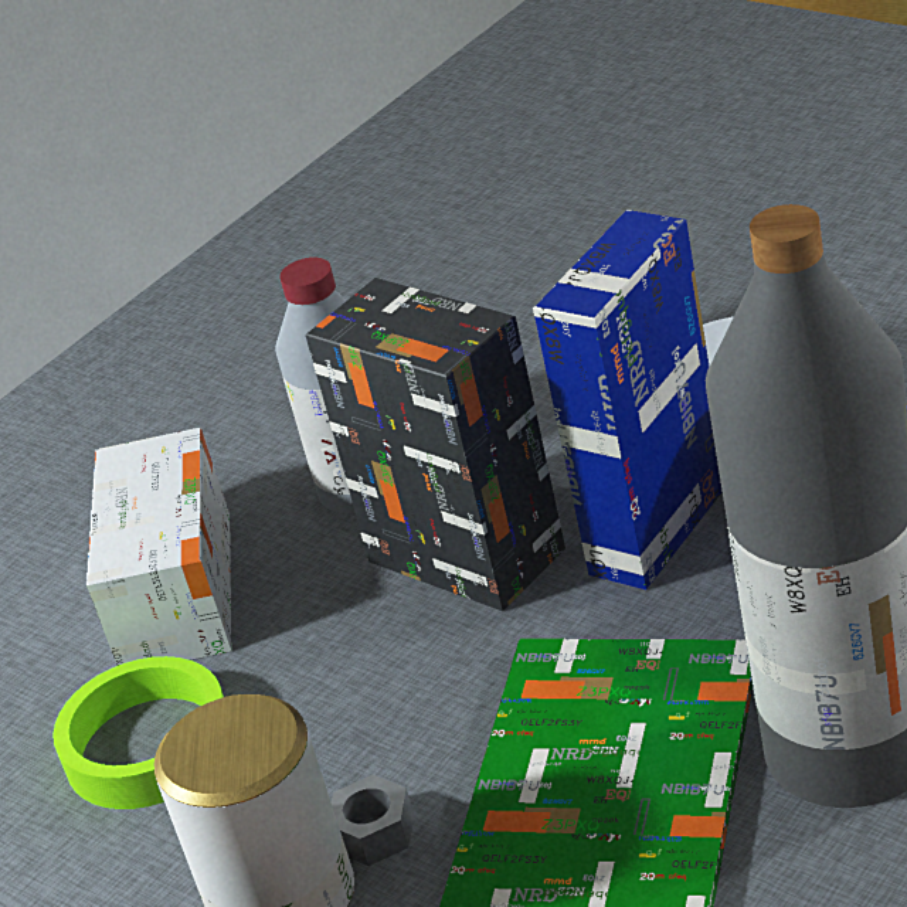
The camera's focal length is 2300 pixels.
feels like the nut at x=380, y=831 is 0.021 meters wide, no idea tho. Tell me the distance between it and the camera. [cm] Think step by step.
Actual size ~ 3.7 cm
Opposite edges: (340, 830), (411, 806)
Apparent size = sqrt((411 - 340)**2 + (830 - 806)**2) = 75 px
Distance = focal length * actual size / apparent size = 2300 * 3.7 / 75 = 113.5 cm
